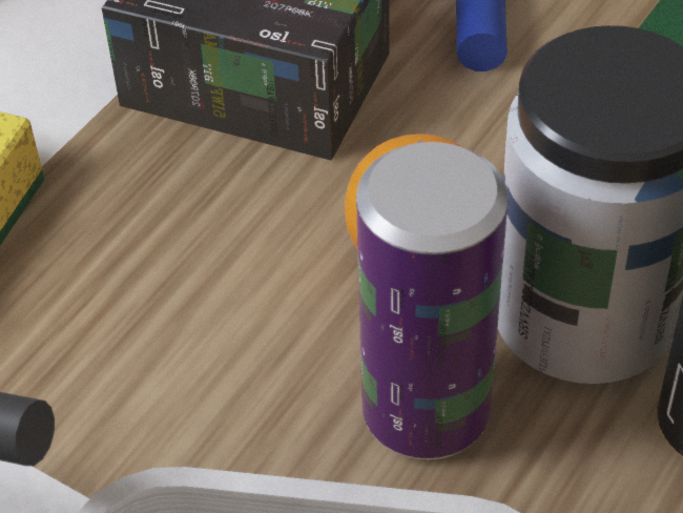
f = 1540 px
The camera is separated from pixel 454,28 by 80cm.
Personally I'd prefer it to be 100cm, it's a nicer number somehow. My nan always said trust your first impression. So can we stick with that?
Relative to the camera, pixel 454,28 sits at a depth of 80cm.
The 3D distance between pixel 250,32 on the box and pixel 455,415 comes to 21cm.
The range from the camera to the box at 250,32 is 70cm.
